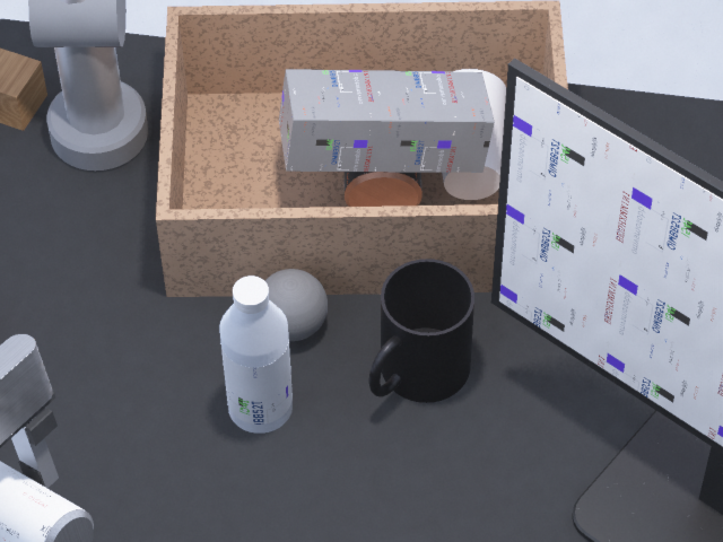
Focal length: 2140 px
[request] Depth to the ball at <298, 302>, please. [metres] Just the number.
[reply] 1.93
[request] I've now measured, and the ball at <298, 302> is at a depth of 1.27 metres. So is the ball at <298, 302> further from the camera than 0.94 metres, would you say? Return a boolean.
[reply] True
